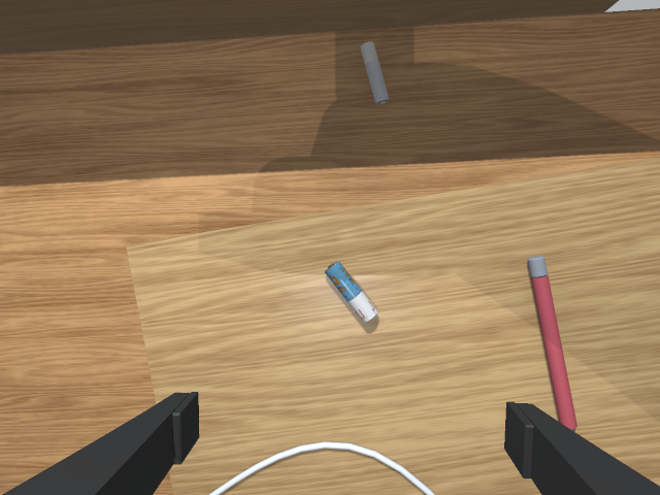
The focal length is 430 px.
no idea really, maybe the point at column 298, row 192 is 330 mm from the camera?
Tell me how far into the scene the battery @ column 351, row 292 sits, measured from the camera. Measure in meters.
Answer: 0.326 metres.
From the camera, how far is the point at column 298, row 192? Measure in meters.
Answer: Somewhere near 0.337 metres.
